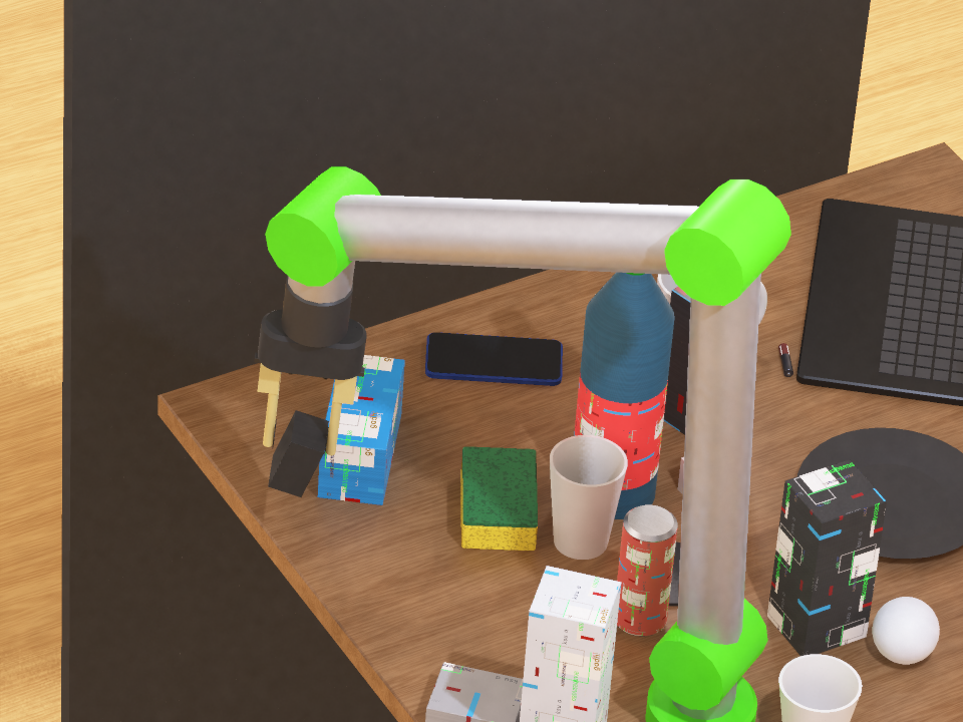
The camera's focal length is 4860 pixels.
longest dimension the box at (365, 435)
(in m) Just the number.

0.16

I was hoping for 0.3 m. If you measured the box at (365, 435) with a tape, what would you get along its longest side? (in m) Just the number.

0.16

